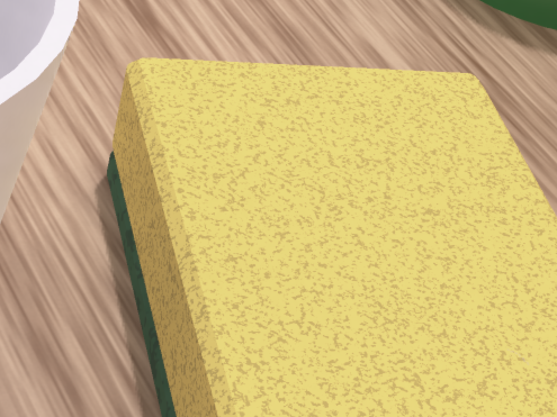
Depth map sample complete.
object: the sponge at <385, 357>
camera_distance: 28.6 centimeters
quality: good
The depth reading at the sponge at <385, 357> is 28.6 centimeters.
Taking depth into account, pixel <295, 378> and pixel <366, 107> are 9.2 centimeters apart.
